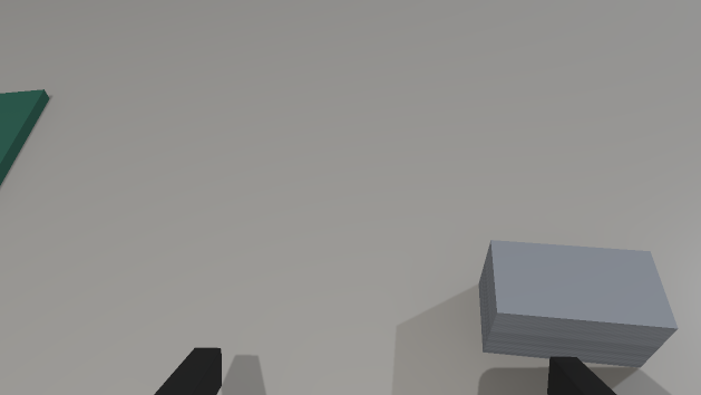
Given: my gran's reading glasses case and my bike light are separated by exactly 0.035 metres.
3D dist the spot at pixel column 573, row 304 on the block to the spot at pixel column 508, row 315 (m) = 0.022
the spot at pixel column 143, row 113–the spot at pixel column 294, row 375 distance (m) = 0.196
